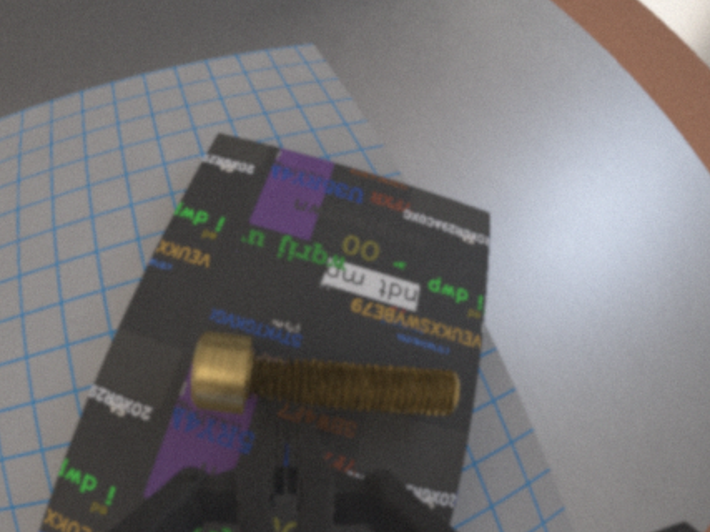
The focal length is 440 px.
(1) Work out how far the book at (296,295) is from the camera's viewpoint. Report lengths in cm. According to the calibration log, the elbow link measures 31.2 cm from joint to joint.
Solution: 16 cm.
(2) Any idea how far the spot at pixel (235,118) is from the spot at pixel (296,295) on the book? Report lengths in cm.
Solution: 11.3 cm
